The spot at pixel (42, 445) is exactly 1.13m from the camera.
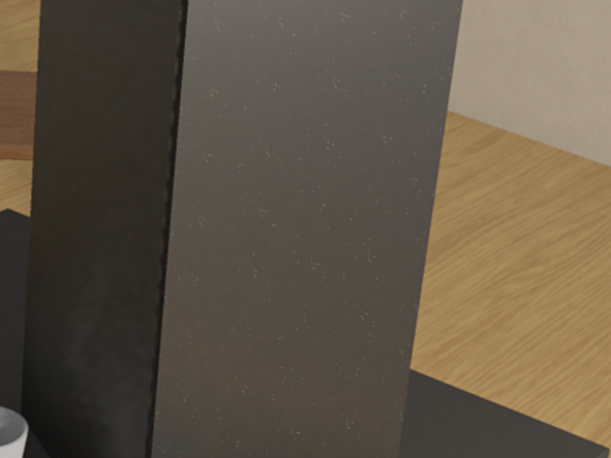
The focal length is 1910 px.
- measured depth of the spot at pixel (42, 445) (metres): 1.13
